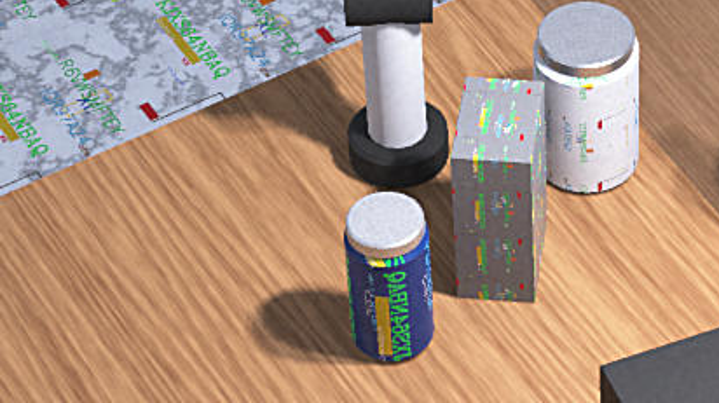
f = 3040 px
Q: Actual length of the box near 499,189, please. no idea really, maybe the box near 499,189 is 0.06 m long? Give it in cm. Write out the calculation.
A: Depth ≈ 247.9 cm
Edges: (496, 78), (501, 298)
Span in pixels = √((501 - 496)² + (298 - 78)²) = 220 px
Actual span = depth × span in pixels / focal length = 247.9 × 220 / 3040 = 17.9 cm
